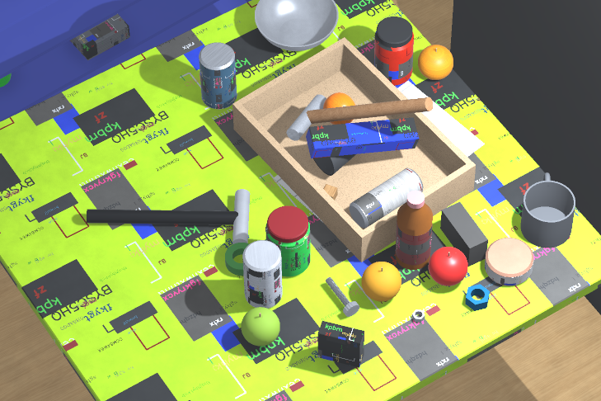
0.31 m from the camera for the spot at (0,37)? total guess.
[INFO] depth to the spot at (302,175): 4.01 m.
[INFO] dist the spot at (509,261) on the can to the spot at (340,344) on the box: 0.35 m.
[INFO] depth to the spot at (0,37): 4.95 m.
